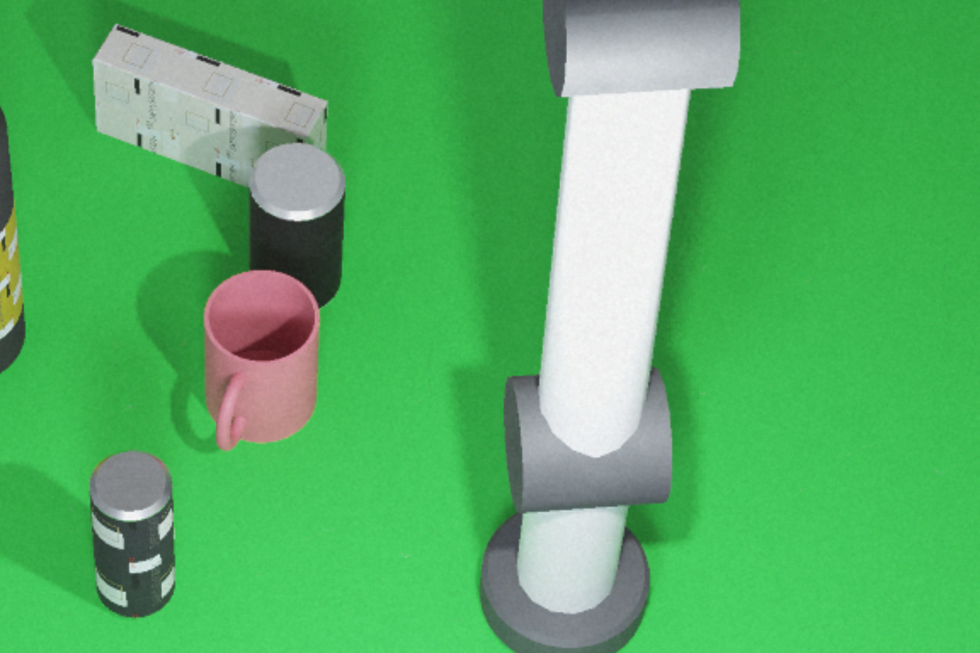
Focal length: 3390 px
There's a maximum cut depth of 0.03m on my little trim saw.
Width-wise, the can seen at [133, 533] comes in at 0.05m.
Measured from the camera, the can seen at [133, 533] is 2.16m away.
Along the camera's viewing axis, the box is 2.41m out.
